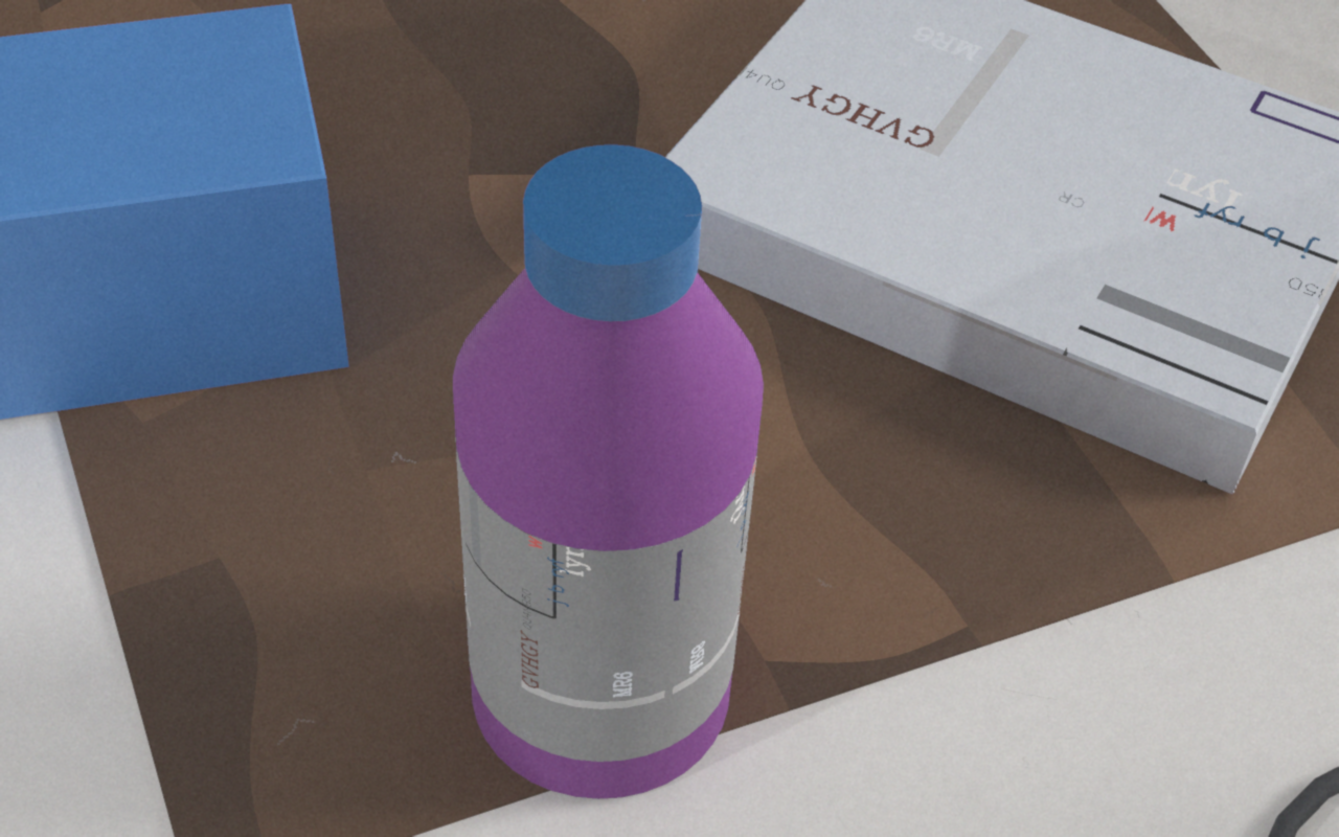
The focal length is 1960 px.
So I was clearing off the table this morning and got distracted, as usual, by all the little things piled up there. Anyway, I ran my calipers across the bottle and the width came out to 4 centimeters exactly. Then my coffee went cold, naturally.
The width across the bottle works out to 4 centimeters.
